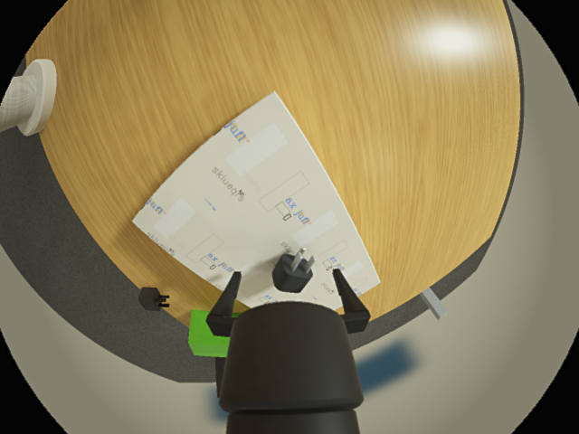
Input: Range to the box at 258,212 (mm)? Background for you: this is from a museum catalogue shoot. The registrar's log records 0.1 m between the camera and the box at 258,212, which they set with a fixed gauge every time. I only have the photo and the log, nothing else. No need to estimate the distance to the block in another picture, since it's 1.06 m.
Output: 100 millimeters
